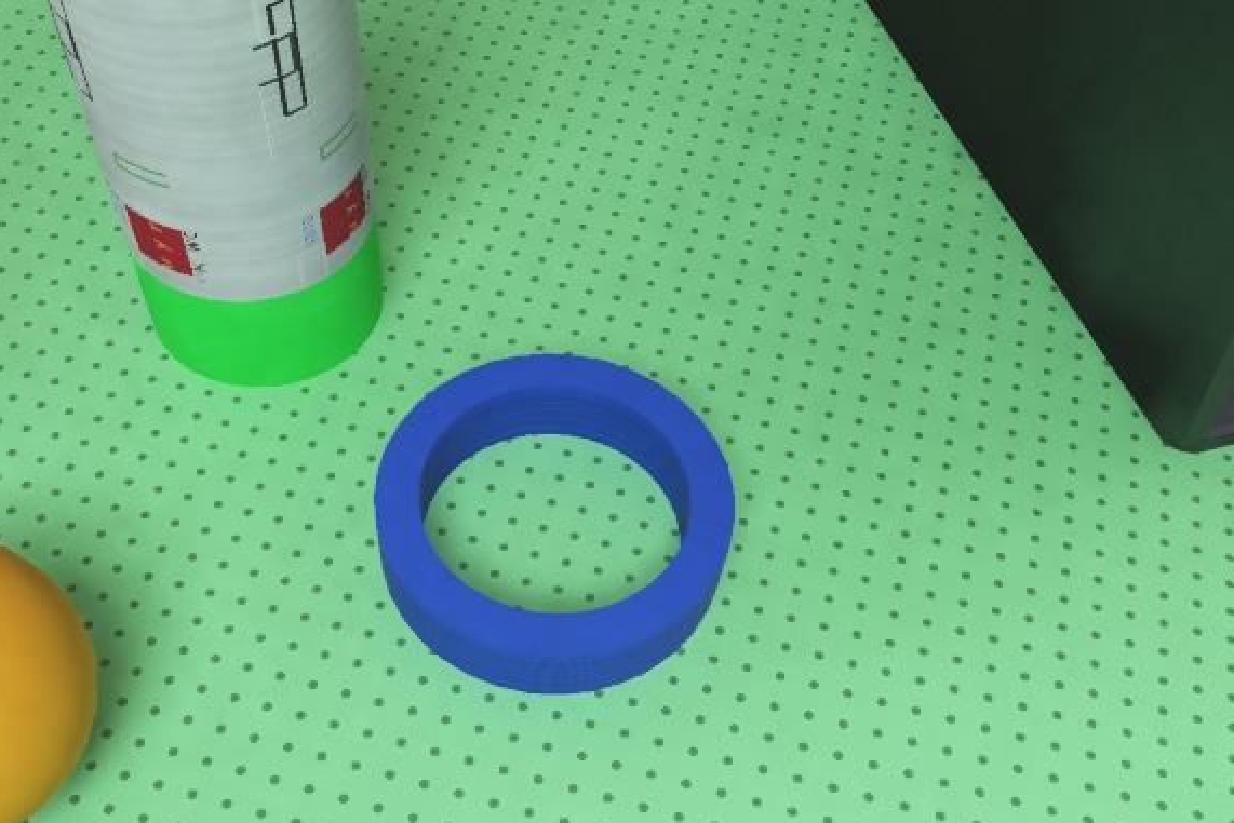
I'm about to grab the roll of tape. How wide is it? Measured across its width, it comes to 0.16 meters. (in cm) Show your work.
Physical size: about 16.0 cm (your figure)
So the width is 16.0 cm.
